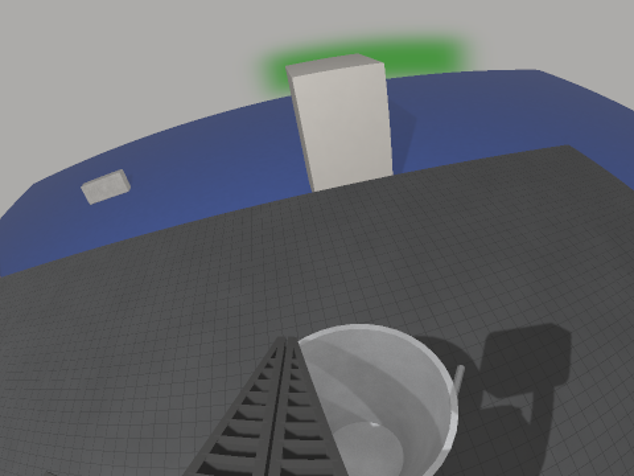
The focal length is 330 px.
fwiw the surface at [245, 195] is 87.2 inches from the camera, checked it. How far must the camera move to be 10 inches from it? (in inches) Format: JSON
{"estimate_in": 77.2}

